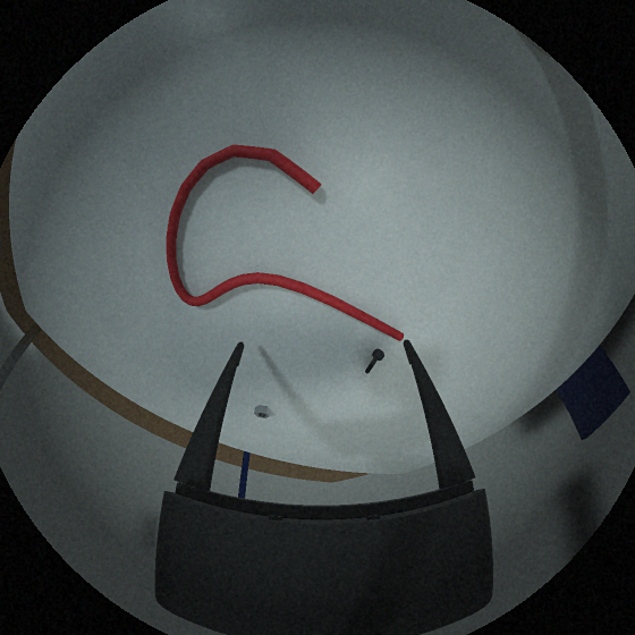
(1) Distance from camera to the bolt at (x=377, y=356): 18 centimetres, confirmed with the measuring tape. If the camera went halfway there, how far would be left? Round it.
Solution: 9 centimetres
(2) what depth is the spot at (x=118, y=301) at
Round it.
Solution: approx. 15 centimetres
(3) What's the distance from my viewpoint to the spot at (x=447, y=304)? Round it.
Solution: approx. 16 centimetres
